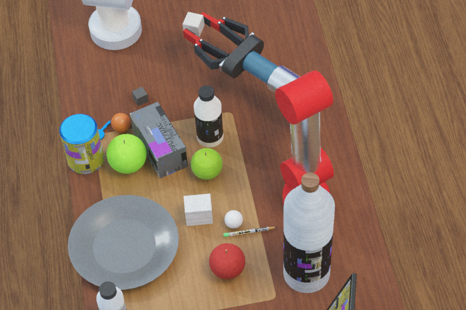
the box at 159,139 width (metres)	0.07
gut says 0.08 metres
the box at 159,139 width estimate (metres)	0.07
